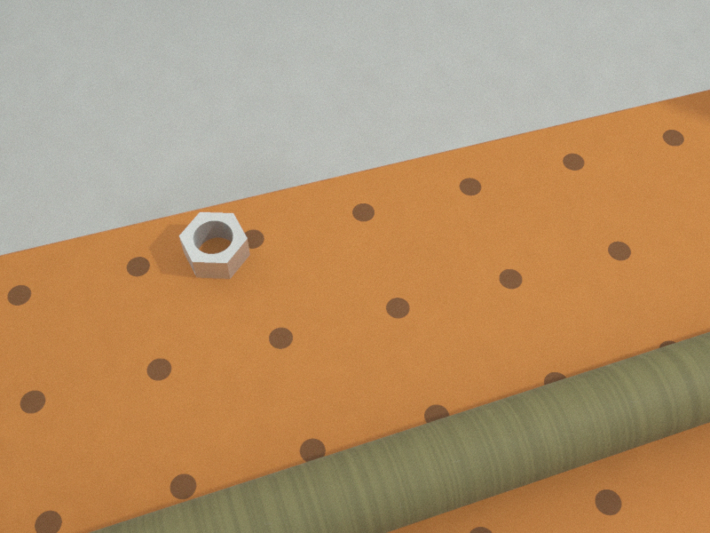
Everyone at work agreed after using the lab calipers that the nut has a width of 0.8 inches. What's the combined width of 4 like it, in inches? It works out to 3.2 inches.
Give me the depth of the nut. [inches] The depth is 12.7 inches.
